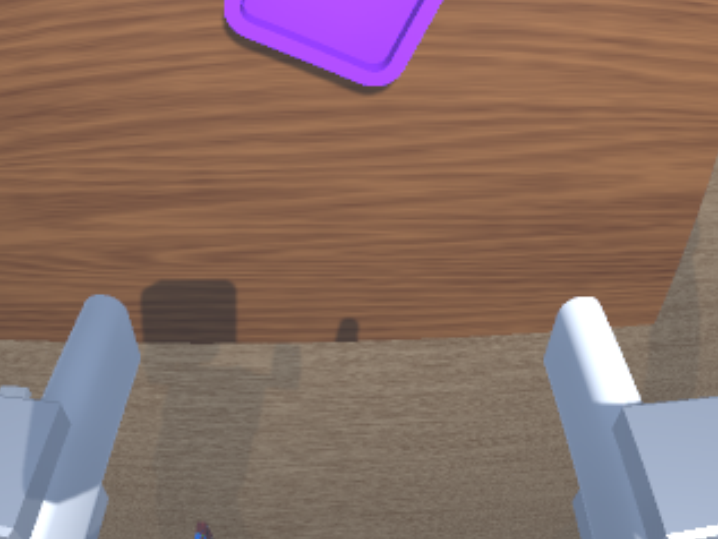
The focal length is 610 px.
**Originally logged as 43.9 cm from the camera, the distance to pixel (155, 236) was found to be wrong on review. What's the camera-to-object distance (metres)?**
Somewhere near 0.36m.

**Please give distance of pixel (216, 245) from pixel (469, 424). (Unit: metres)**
1.878m

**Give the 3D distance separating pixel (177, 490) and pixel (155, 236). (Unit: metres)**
2.328m or so.

